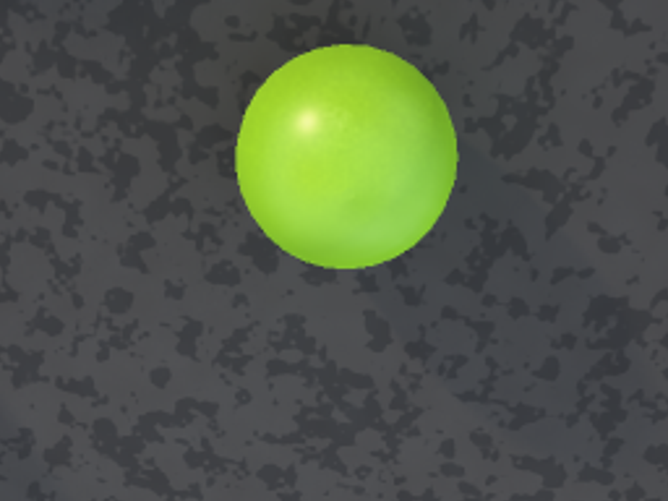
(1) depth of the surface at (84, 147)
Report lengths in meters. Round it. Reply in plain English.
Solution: Seen from the camera, the surface at (84, 147) lies at a depth of 0.31 meters.
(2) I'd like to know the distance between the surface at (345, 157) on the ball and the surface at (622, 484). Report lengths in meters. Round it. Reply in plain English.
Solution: From the surface at (345, 157) on the ball to the surface at (622, 484) it is 0.17 meters.
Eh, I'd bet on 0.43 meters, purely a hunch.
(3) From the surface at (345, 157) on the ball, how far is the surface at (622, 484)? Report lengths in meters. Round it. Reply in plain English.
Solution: Taking depth into account, the surface at (345, 157) on the ball and the surface at (622, 484) are 0.17 meters apart.
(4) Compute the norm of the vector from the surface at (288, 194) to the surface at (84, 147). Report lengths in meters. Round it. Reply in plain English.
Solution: The 3D distance between the surface at (288, 194) and the surface at (84, 147) comes to 0.08 meters.
